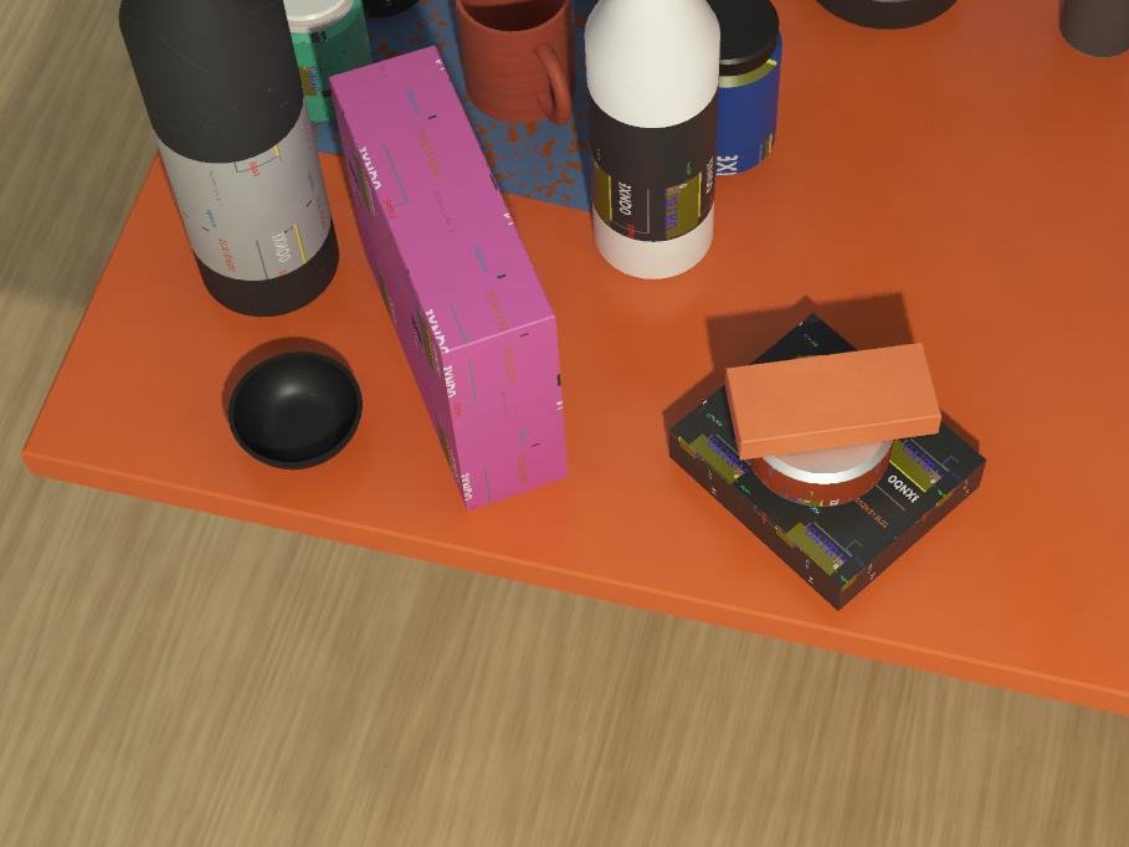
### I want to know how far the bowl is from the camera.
50.7 inches

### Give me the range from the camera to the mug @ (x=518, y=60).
52.9 inches

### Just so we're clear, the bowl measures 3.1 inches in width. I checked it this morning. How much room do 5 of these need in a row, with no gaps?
15.5 inches

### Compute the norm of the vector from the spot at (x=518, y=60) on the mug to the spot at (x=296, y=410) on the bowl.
10.4 inches

